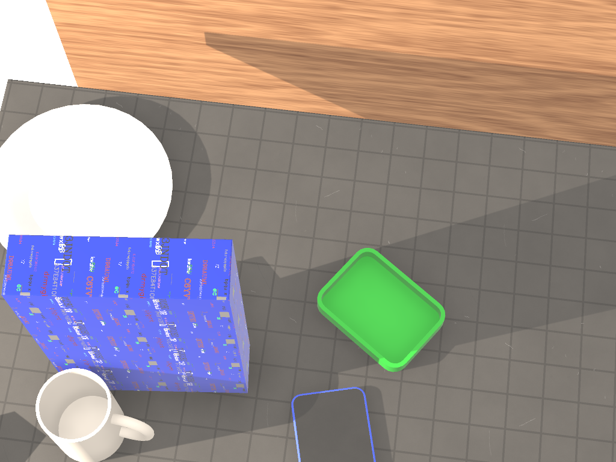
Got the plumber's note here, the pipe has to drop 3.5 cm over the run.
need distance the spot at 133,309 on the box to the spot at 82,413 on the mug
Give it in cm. About 27.8 cm apart.
